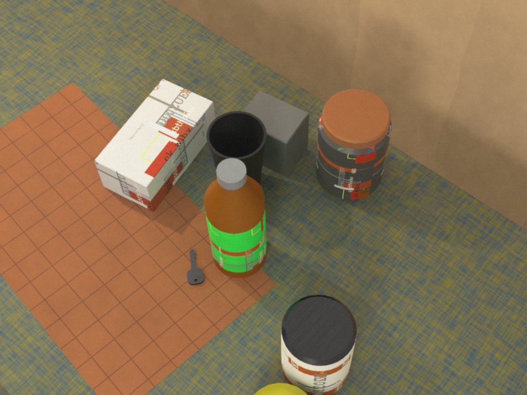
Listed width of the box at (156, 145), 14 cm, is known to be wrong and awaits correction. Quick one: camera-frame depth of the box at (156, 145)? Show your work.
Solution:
Actual span: about 9.4 cm
Edge pixels: (127, 120), (188, 166)
Span in the image = sqrt((188 - 127)^2 + (166 - 120)^2) = 76 px
Focal length: about 770 px
Depth = focal length * actual span / span in the image = 770 * 9.4 / 76 = 95.2 cm
